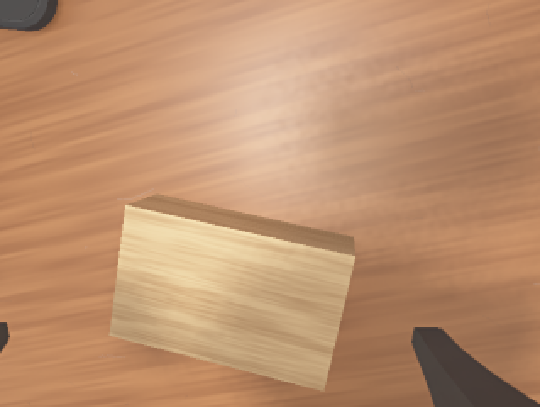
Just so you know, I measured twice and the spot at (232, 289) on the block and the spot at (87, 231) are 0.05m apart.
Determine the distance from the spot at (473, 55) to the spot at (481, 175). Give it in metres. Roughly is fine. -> ~0.03m
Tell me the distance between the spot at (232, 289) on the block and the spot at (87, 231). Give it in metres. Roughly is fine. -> 0.05m
